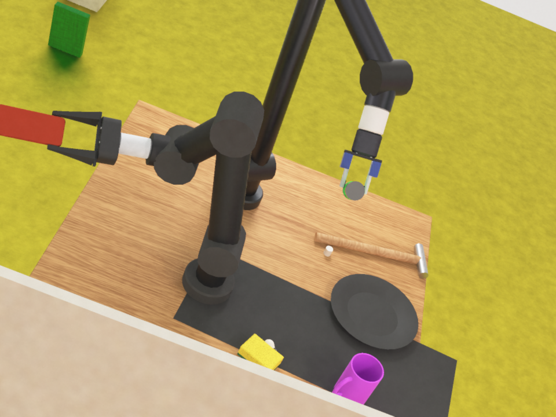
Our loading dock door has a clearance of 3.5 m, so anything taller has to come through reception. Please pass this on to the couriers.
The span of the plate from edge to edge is 0.24 m.
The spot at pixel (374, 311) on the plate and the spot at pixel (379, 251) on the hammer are 0.21 m apart.
